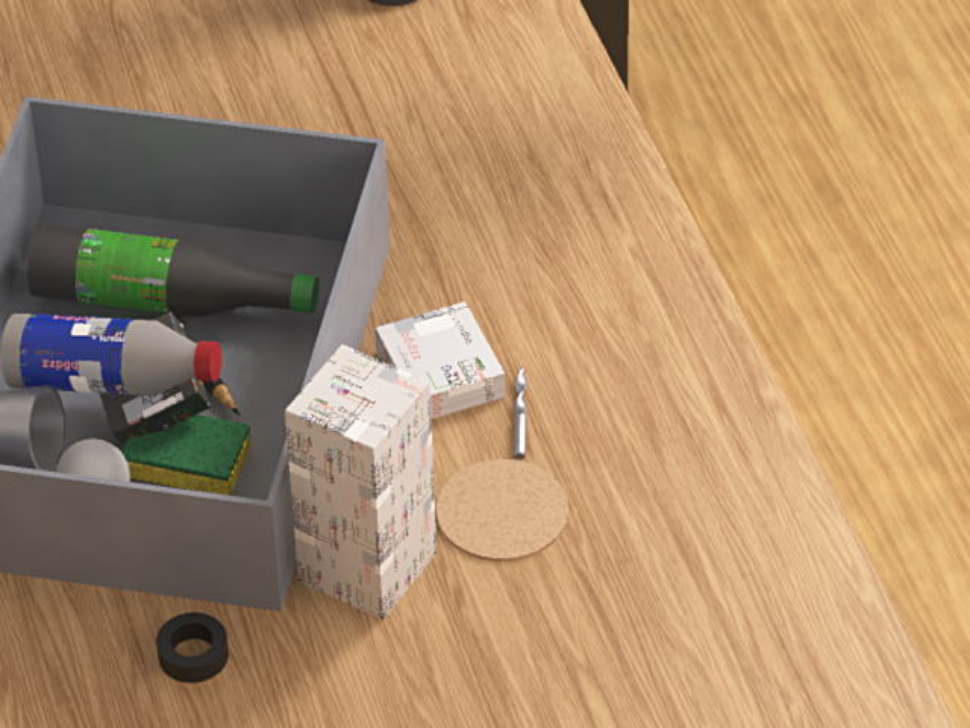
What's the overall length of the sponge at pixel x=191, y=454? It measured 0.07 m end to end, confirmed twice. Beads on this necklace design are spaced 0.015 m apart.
0.07 m
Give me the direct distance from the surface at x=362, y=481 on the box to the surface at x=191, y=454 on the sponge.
0.18 m
